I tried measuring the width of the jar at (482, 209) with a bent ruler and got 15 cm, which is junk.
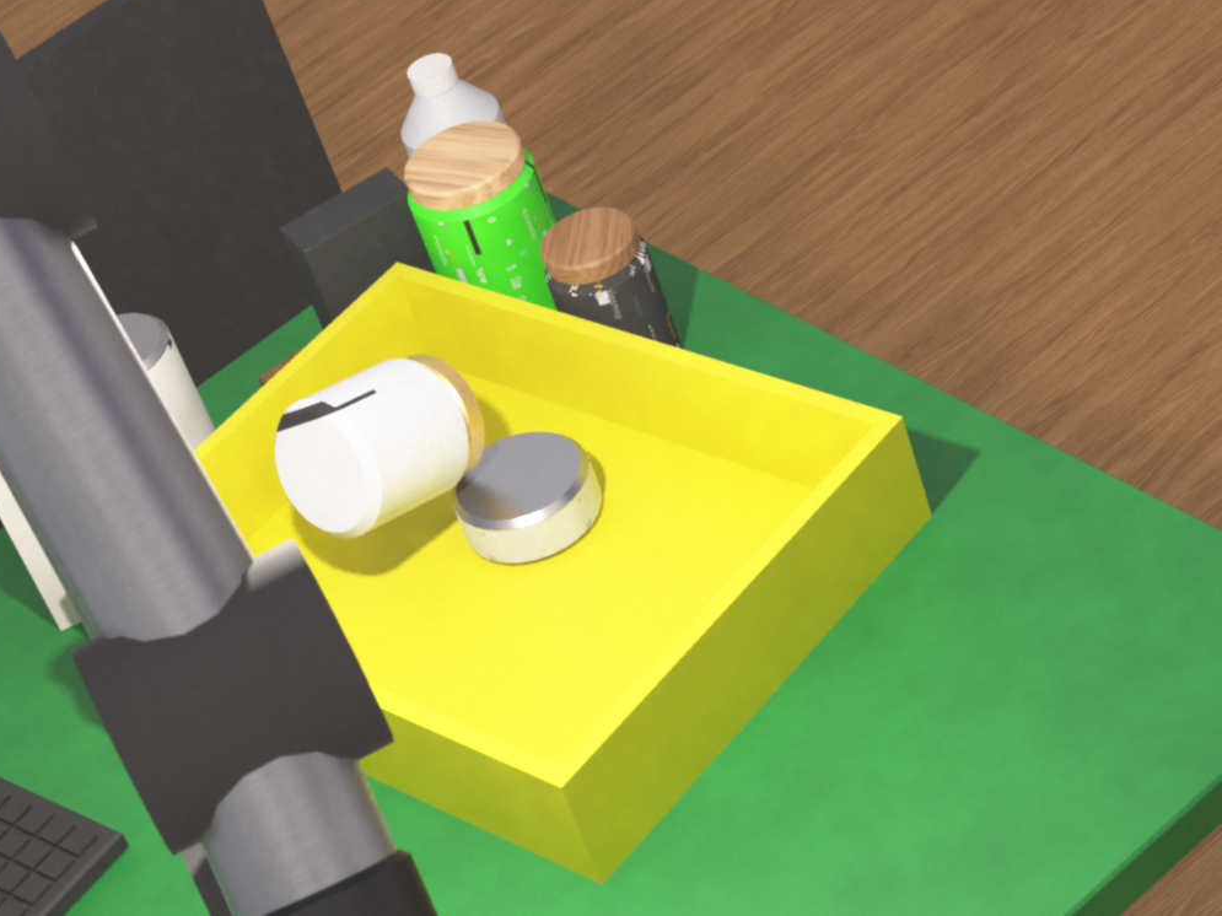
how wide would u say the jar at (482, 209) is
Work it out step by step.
Distance from the camera ≈ 197.7 cm
Edges: (426, 247), (548, 202)
Span in pixels = √((548 - 426)² + (247 - 202)²) = 130 px
Focal length ≈ 3160 px
Actual span = distance from the camera · span in pixels / focal length = 197.7 · 130 / 3160 = 8.1 cm
